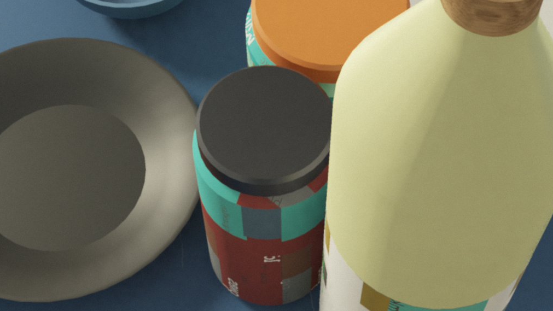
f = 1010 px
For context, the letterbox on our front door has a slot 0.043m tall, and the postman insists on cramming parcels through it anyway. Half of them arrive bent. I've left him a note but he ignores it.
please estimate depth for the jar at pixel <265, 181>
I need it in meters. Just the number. 0.44
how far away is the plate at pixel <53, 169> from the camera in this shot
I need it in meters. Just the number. 0.603
